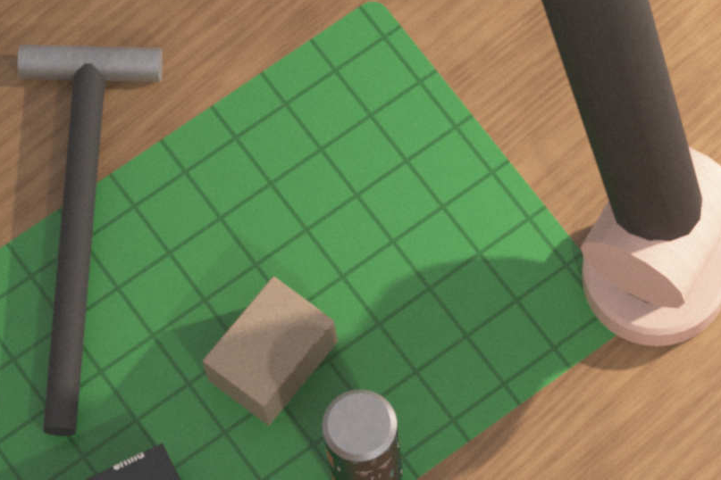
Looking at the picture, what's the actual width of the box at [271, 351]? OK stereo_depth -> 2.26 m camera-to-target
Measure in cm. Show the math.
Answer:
Distance ≈ 226.0 cm (your figure)
Edge pixels: (232, 397), (309, 303)
Size in the image = √((309 - 232)² + (397 - 303)²) = 122 px
Focal length ≈ 3020 px
True size = distance × size in the image / focal length = 226.0 × 122 / 3020 = 9.1 cm
